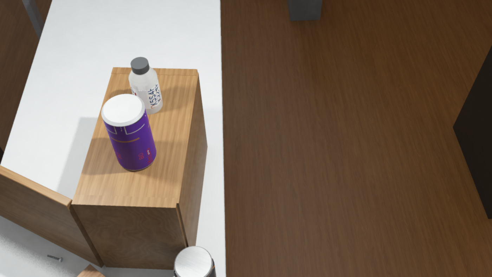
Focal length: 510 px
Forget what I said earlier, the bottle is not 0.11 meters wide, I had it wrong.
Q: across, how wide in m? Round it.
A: 0.05 meters.
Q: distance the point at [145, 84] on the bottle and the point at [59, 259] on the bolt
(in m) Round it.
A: 0.4 meters.
